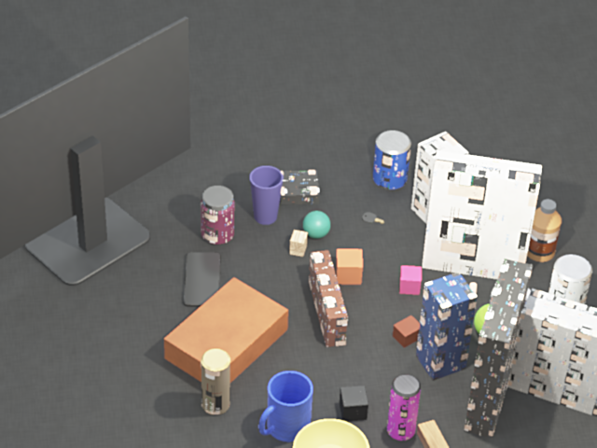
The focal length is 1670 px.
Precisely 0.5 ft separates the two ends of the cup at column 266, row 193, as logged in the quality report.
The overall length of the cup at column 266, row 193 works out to 0.5 ft.
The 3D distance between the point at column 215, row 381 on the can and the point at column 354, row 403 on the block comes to 1.1 ft.
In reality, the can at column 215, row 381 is 0.2 ft wide.
